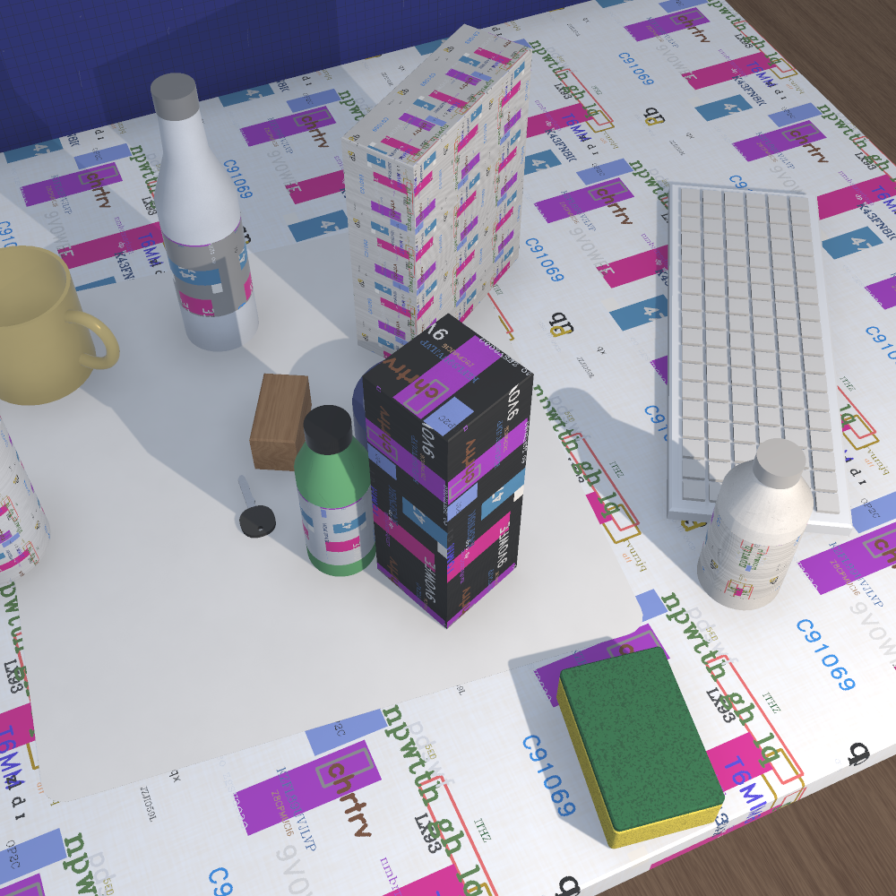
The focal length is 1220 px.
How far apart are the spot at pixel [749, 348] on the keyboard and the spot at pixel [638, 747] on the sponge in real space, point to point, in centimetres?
about 36.6 centimetres
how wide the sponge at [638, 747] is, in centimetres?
about 7.3 centimetres
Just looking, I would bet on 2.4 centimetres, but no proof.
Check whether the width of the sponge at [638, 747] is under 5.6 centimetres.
no
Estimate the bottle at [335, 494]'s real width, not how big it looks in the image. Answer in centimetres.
about 4.7 centimetres
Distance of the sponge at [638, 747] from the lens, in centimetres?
about 73.7 centimetres
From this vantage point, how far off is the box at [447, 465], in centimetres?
about 68 centimetres
